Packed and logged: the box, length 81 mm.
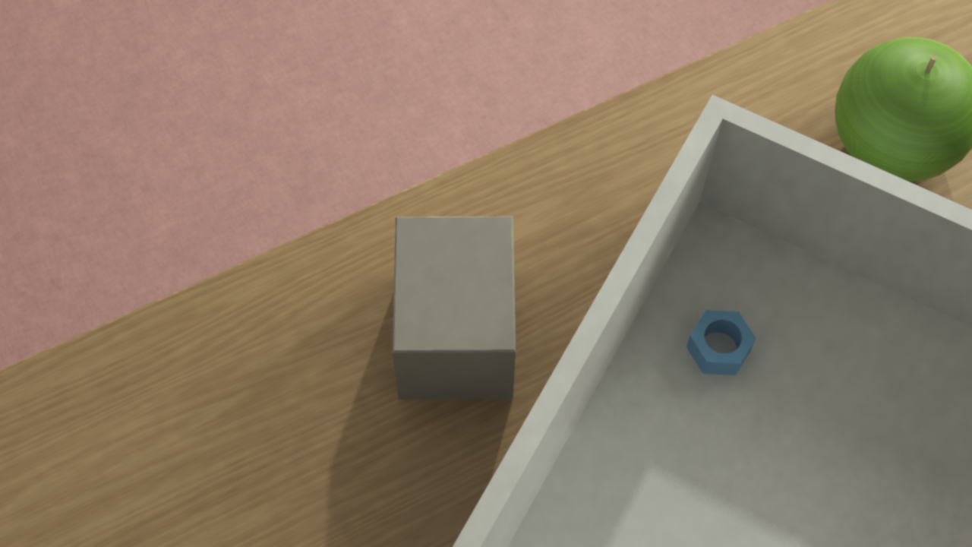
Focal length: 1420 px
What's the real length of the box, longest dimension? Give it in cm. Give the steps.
Actual size ≈ 8.1 cm (given)
Answer: 8.1 cm
